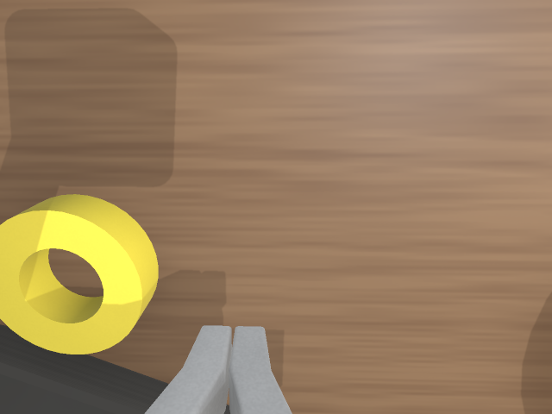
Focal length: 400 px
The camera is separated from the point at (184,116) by 5.8 inches.
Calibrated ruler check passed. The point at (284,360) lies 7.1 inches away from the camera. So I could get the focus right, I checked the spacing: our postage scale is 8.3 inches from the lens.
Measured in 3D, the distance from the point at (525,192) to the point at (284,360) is 4.7 inches.
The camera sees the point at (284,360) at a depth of 7.1 inches.
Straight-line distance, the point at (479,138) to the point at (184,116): 4.2 inches.
